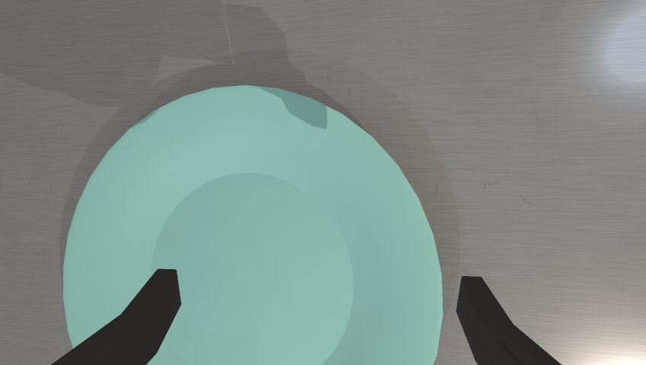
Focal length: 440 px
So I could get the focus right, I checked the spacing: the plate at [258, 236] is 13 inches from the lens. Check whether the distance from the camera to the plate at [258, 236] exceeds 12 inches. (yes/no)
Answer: Yes.
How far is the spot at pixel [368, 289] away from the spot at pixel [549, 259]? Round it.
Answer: 5 inches.
